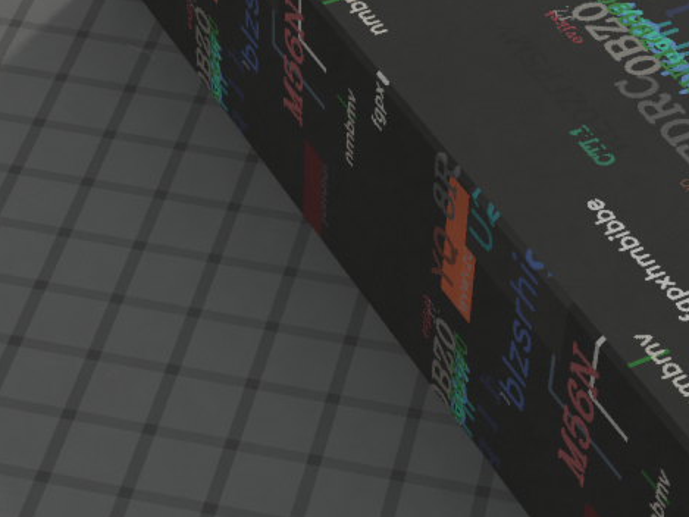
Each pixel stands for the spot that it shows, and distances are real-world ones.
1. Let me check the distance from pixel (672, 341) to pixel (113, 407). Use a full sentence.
In the real scene, pixel (672, 341) and pixel (113, 407) are separated by 3.2in, point to point.
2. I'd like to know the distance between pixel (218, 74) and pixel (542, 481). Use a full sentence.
Between pixel (218, 74) and pixel (542, 481), the distance is 3.6in.
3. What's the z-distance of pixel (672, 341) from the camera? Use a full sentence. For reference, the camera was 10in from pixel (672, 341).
The camera sees pixel (672, 341) at a depth of 10in.
